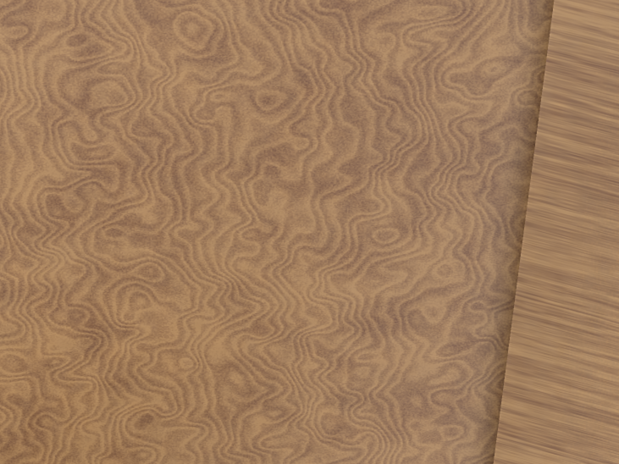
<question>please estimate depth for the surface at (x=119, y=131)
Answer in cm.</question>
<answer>81.5 centimeters</answer>
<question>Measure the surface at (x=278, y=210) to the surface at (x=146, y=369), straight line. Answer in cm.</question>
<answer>7.4 centimeters</answer>
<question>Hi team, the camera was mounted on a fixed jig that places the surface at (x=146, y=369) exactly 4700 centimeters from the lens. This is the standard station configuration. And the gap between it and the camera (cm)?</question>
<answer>It looks closer to 88.5 centimeters, so I'd double-check that 4700 centimeters.</answer>
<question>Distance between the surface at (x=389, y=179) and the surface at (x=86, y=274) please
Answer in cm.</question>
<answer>8.8 centimeters</answer>
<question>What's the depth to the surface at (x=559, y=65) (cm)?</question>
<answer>79.5 centimeters</answer>
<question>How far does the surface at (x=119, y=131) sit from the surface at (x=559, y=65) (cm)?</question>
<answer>11.5 centimeters</answer>
